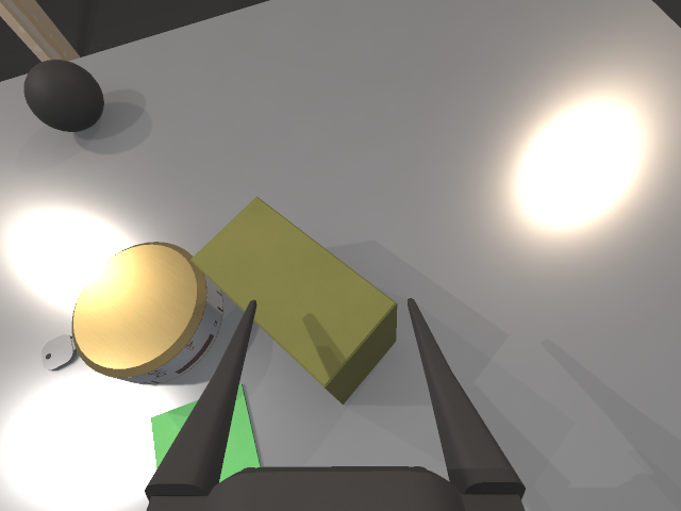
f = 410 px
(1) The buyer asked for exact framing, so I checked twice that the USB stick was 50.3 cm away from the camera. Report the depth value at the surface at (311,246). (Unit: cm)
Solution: 19.7 cm.
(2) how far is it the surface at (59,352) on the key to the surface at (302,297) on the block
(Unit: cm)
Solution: 19 cm.
